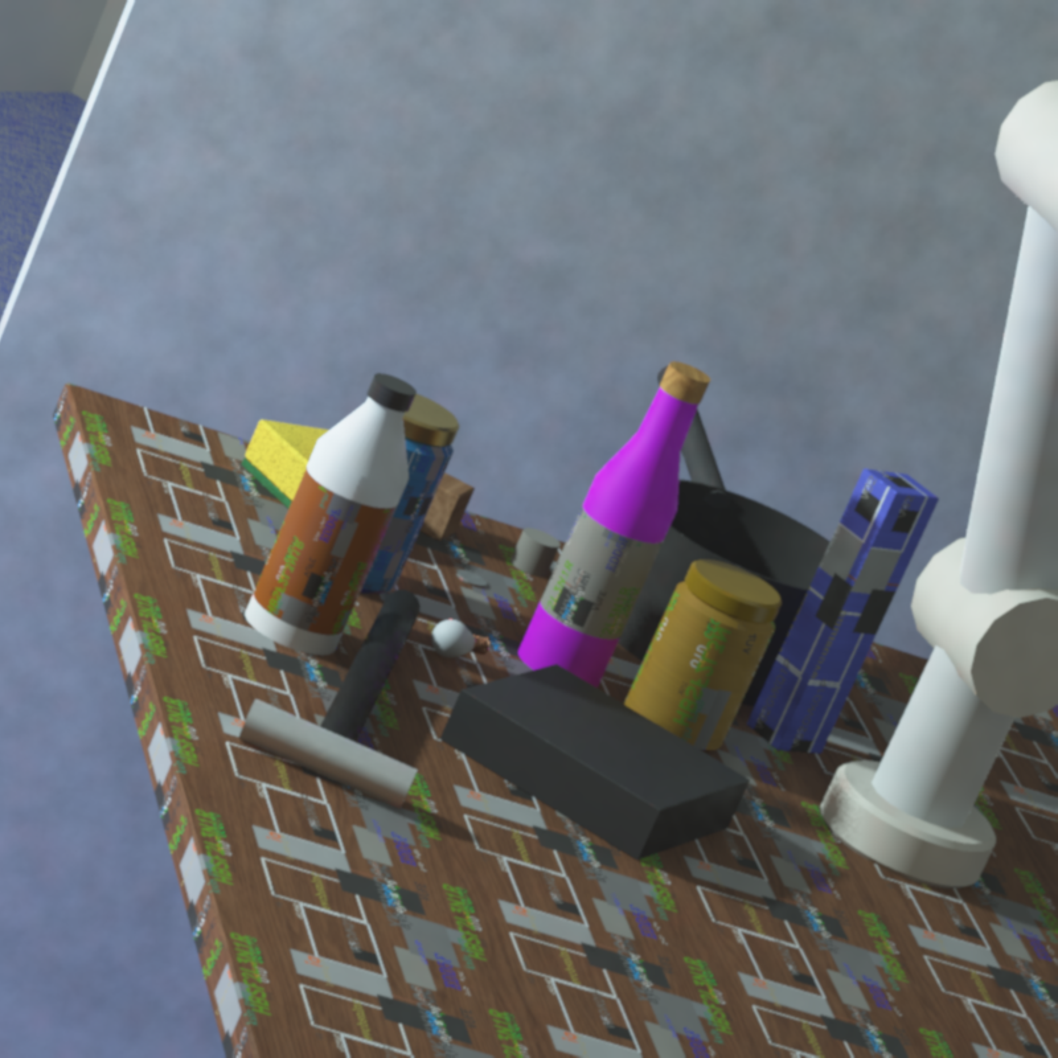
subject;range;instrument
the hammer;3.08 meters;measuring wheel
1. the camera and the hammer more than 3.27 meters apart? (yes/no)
No
